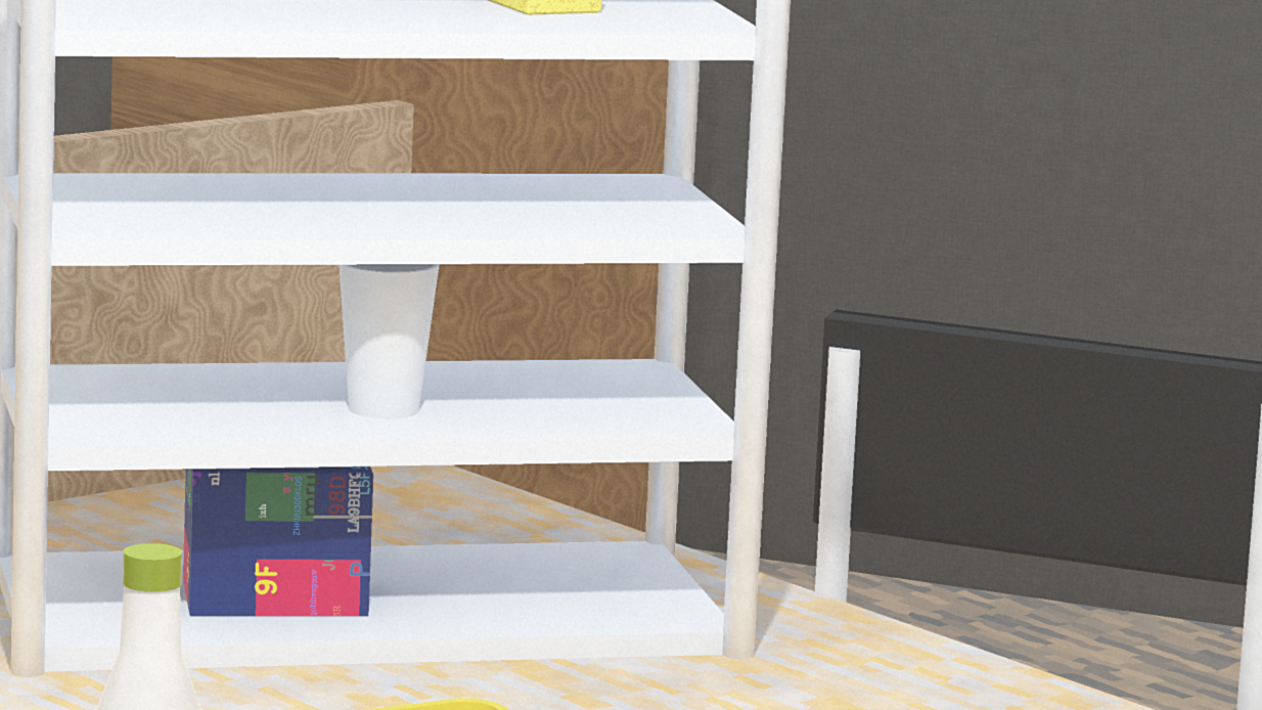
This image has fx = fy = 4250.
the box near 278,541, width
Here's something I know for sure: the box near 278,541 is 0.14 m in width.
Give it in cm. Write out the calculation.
Physical span: about 14.0 cm, as given
No estimate is needed, so the answer is 14.0 cm.
